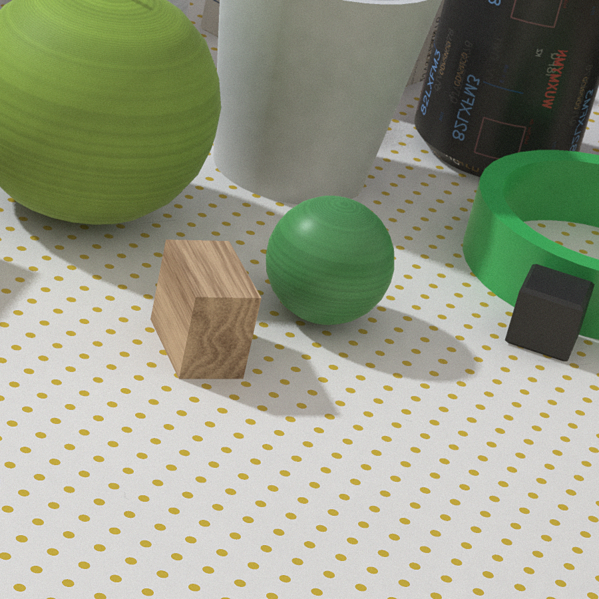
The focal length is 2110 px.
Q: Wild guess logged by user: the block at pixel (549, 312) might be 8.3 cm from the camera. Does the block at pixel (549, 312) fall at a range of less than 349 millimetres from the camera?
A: nope
